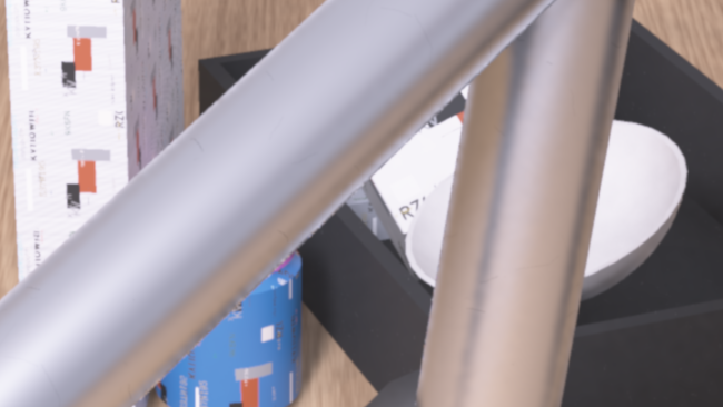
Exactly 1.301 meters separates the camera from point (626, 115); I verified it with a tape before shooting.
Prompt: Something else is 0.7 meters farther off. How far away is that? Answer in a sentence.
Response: That would be 2.001 meters.

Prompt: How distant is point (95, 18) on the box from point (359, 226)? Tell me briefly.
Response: 0.156 meters

